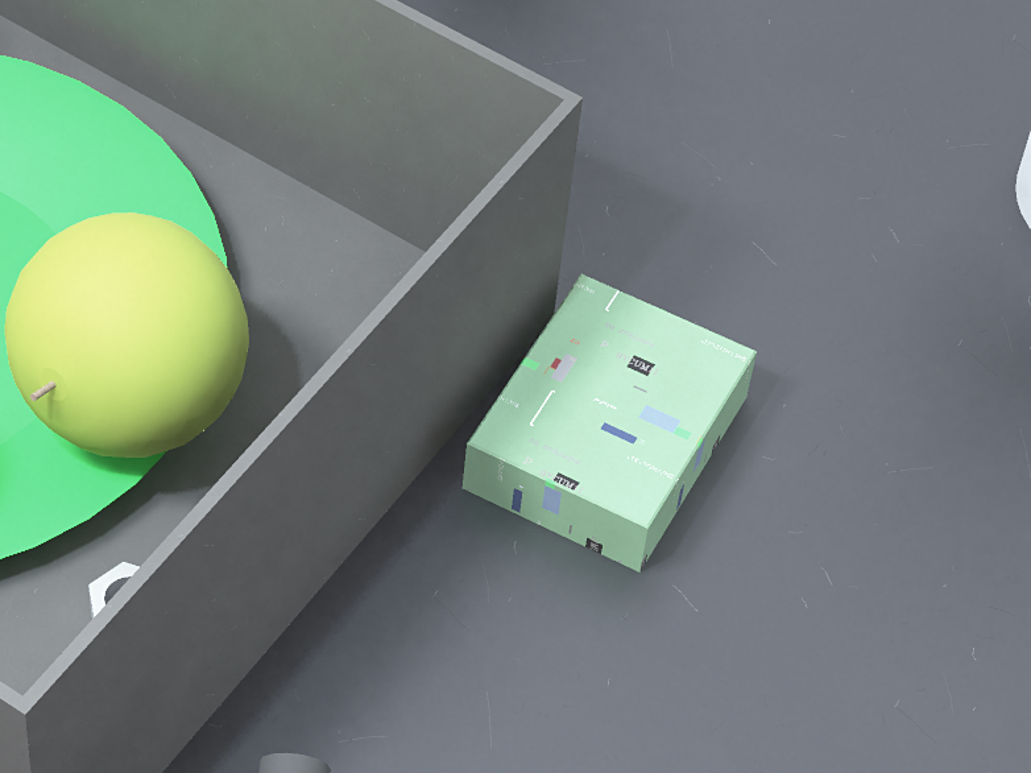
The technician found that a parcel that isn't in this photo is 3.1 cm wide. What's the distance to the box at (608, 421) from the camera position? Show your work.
Real size ≈ 7.3 cm
Opposite edges: (519, 365), (698, 474)
Size in pixels = √((698 - 519)² + (474 - 365)²) = 210 px
Focal length ≈ 3090 px
Depth = focal length · real size / size in pixels = 3090 · 7.3 / 210 = 107.4 cm
